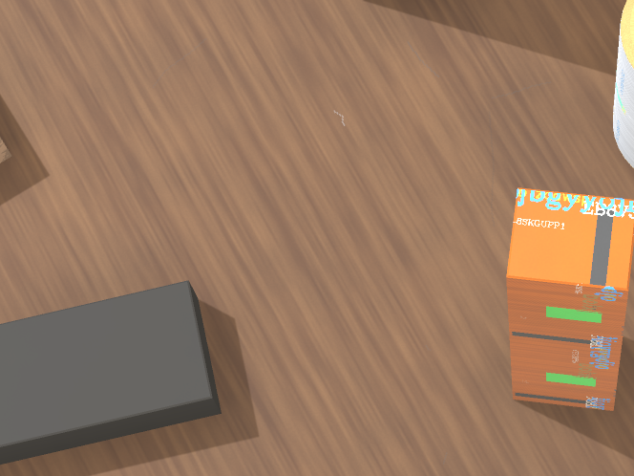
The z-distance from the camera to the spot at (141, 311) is 105.2cm.
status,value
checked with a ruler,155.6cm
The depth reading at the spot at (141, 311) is 155.6cm.
